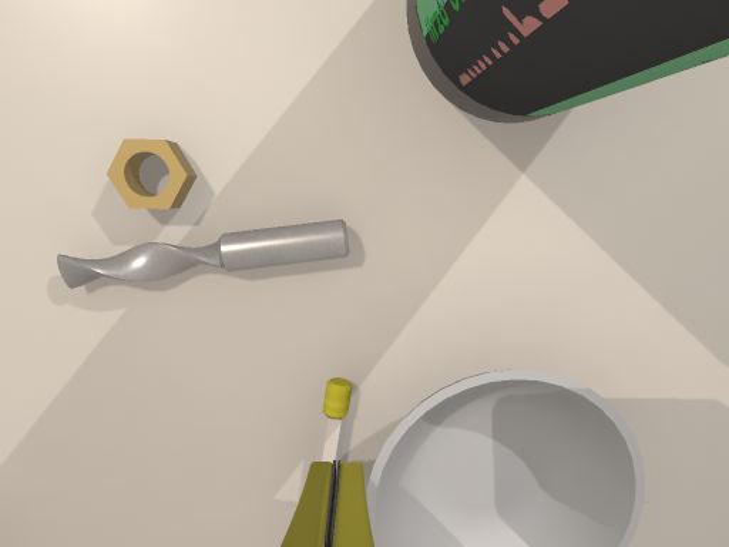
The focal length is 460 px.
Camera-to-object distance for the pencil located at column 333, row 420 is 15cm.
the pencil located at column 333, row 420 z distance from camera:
15cm
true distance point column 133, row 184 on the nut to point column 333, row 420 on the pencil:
9.4cm
